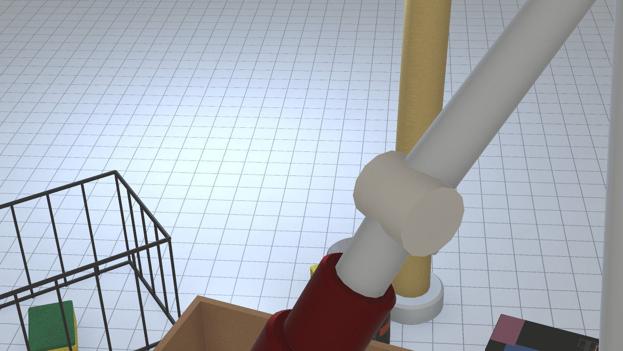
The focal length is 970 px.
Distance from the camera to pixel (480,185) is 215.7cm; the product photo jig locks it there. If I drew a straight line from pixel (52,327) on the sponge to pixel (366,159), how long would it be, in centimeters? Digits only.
86.2
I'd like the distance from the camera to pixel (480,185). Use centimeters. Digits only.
215.7
